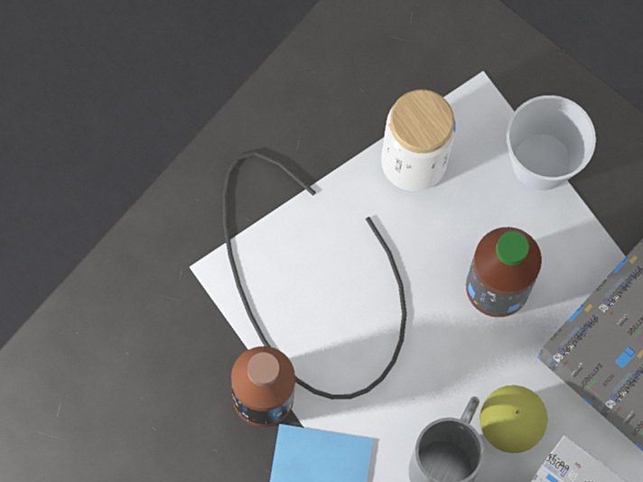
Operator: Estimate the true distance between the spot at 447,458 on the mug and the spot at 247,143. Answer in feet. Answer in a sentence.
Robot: The Euclidean distance from the spot at 447,458 on the mug to the spot at 247,143 measures 1.3ft.
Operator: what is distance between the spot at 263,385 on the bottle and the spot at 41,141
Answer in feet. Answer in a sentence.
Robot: In the real scene, the spot at 263,385 on the bottle and the spot at 41,141 are separated by 4.2ft, point to point.
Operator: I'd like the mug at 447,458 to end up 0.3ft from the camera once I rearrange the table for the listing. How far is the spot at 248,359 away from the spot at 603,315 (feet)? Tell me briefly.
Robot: Straight-line distance, the spot at 248,359 to the spot at 603,315: 1.2ft.
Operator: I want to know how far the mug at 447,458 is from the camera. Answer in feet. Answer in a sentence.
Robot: The camera sees the mug at 447,458 at a depth of 7.4ft.
